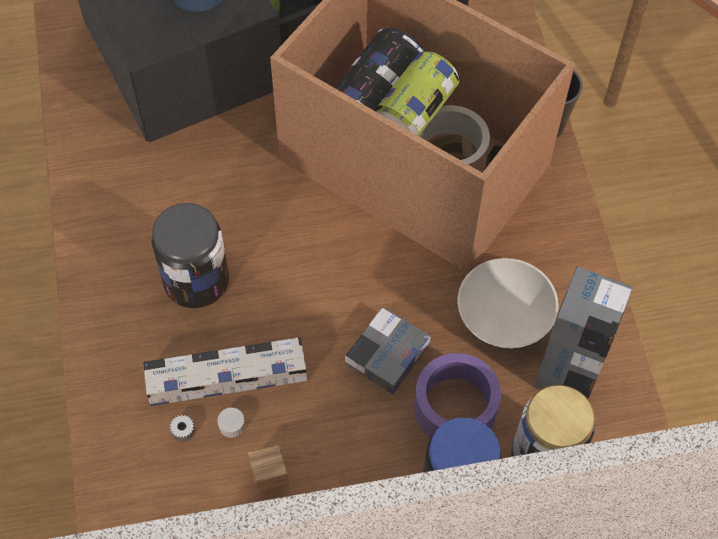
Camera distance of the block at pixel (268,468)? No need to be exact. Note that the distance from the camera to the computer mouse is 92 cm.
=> roughly 145 cm
